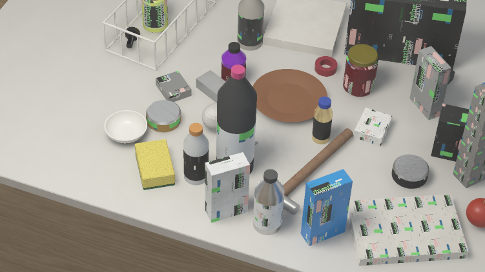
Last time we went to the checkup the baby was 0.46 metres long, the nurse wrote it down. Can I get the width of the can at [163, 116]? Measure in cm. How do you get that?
Depth ~ 256.9 cm
Opposite edges: (146, 116), (181, 116)
Size in pixels = 181 - 146 = 35 px
Focal length ~ 1070 px
Actual size = depth * size in pixels / focal length = 256.9 * 35 / 1070 = 8.4 cm
